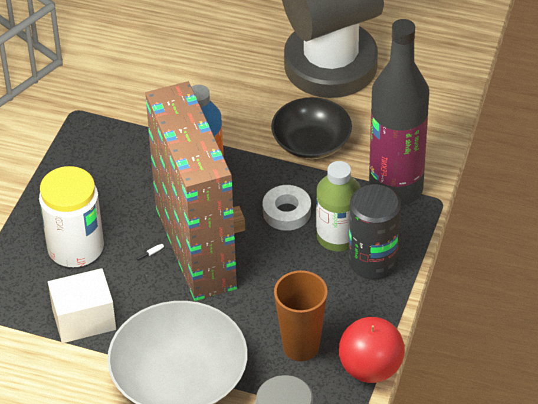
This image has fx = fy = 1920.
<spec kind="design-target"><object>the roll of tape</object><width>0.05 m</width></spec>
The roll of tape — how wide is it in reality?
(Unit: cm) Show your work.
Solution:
Depth ≈ 260.4 cm
Endpoints: (263, 207), (310, 207)
Apparent size = 310 - 263 = 47 px
True size = depth · apparent size / focal length = 260.4 · 47 / 1920 = 6.4 cm
